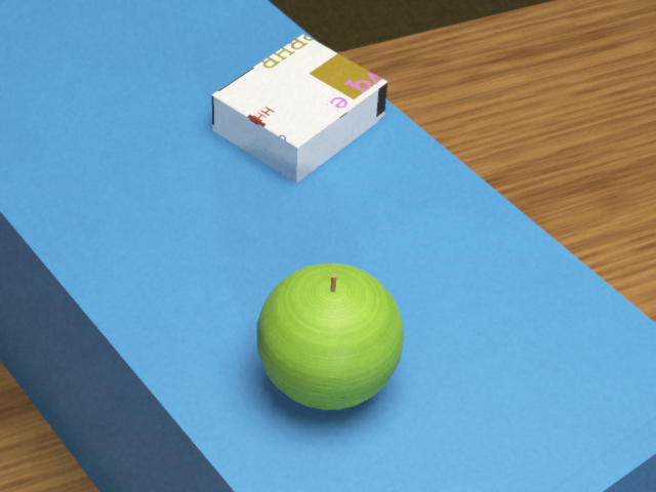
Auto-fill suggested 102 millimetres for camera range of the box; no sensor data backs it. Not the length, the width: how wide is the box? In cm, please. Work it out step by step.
Distance: about 80.1 cm
Edges: (242, 148), (354, 63)
Size in pixels = sqrt((354 - 242)^2 + (148 - 63)^2) = 141 px
Focal length: about 1320 px
Actual size = distance * size in pixels / focal length = 80.1 * 141 / 1320 = 8.6 cm
